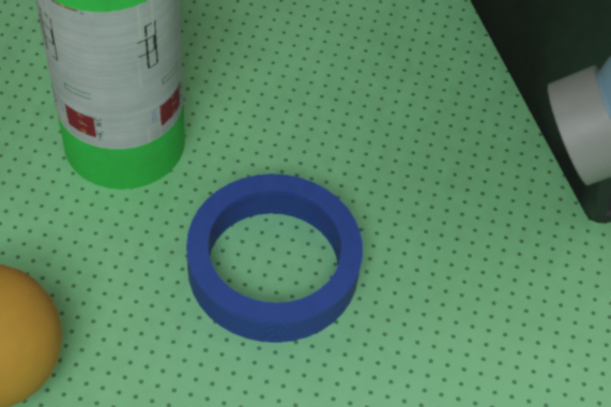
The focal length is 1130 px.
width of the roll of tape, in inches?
3.9 inches
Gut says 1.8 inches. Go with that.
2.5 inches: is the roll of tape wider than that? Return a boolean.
True
